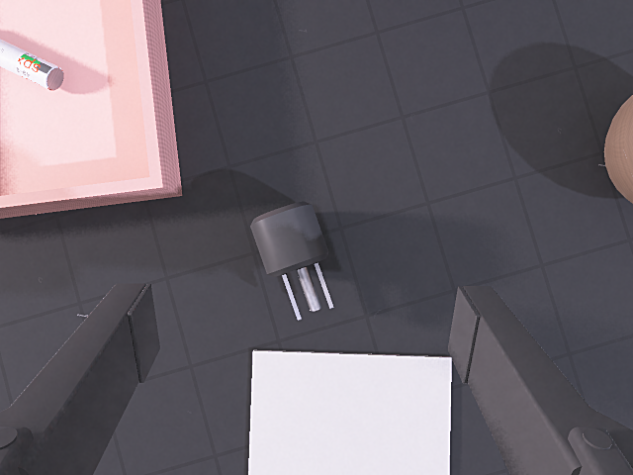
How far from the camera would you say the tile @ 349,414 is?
Around 18.9 centimeters
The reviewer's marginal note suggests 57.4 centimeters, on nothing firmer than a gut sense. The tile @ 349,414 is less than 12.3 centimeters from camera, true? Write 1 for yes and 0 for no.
0
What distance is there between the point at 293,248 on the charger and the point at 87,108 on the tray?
Around 11.4 centimeters
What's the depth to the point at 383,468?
Around 18.8 centimeters
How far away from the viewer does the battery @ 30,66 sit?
Around 18.5 centimeters
